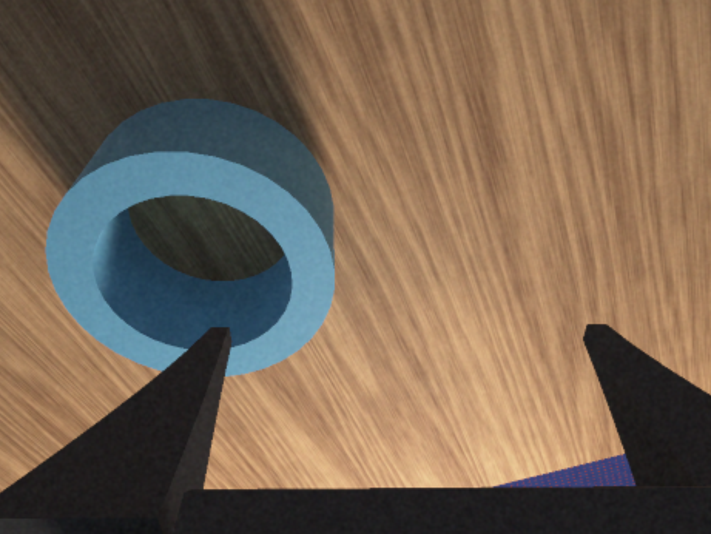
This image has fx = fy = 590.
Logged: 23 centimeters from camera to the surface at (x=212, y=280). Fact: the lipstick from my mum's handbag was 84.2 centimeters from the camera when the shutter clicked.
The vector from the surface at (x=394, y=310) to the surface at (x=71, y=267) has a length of 12.2 centimeters.
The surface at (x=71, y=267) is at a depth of 17.8 centimeters.
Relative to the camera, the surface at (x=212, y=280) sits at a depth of 23 centimeters.
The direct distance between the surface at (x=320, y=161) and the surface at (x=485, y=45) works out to 6.4 centimeters.
